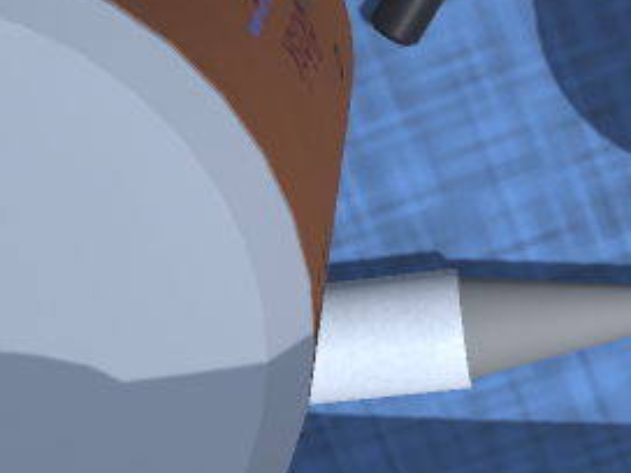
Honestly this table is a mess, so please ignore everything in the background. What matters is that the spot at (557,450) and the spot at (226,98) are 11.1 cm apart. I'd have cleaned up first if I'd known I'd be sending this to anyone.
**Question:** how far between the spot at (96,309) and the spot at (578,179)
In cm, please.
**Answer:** 9.7

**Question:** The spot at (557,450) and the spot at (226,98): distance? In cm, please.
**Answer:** 11.1

